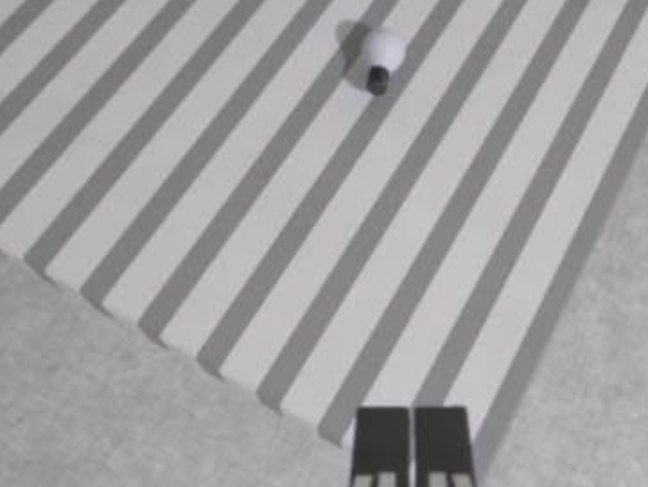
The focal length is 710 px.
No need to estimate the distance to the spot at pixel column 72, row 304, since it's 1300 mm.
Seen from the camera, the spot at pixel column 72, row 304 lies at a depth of 1300 mm.
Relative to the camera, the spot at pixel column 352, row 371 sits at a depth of 327 mm.
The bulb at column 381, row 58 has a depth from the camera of 376 mm.
